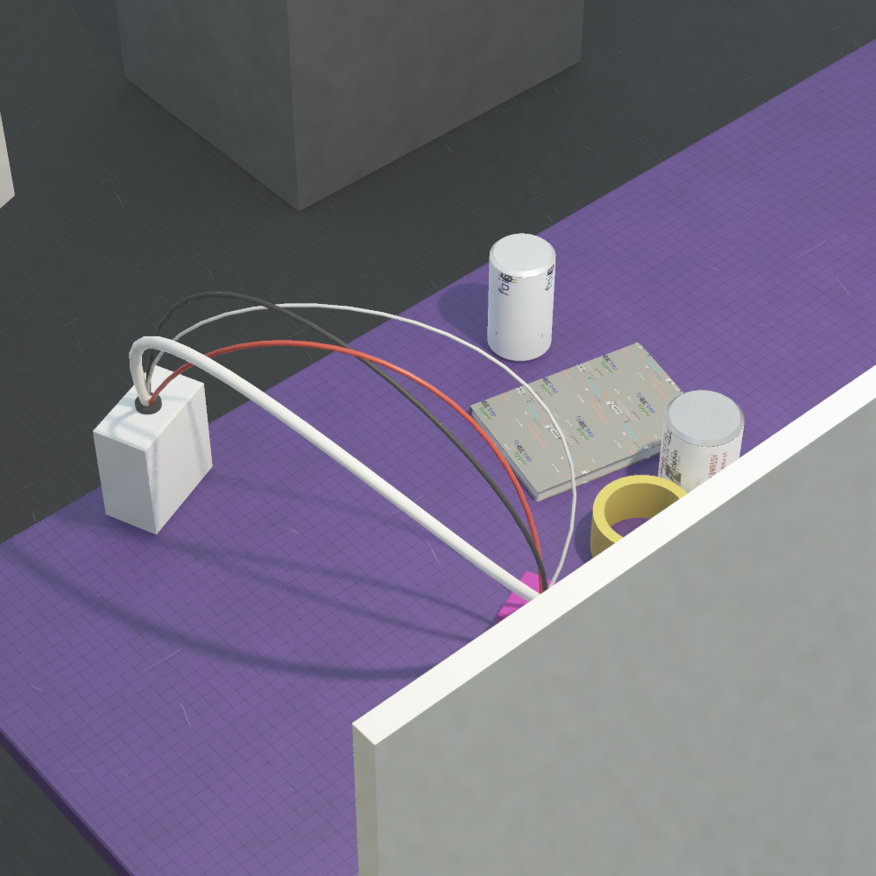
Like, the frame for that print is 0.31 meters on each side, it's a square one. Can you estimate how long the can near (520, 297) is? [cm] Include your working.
Distance from the camera ≈ 218.1 cm
Edge pixels: (519, 361), (522, 234)
Size in pixels = √((522 − 519)² + (361 − 234)²) = 127 px
Focal length ≈ 2160 px
Physical size = distance from the camera × size in pixels / focal length = 218.1 × 127 / 2160 = 12.8 cm
